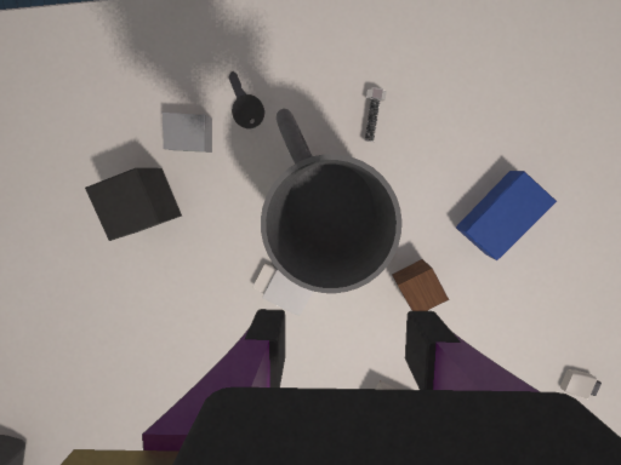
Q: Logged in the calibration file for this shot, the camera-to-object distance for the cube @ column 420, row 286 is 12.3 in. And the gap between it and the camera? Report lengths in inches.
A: 12.3
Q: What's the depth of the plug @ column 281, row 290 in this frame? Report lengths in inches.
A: 13.4
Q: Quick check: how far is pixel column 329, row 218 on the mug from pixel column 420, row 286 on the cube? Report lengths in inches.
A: 4.1
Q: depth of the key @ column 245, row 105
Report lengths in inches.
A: 12.7
